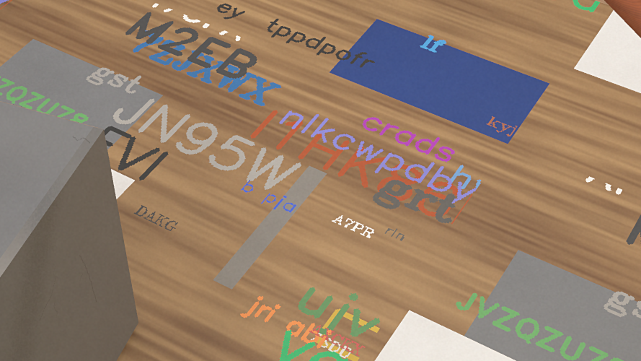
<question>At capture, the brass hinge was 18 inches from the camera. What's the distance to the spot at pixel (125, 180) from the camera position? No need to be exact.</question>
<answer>17 inches</answer>
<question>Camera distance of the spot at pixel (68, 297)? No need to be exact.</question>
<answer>13 inches</answer>
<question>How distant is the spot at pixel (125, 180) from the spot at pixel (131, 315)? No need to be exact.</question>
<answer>3 inches</answer>
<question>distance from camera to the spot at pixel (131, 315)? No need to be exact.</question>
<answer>15 inches</answer>
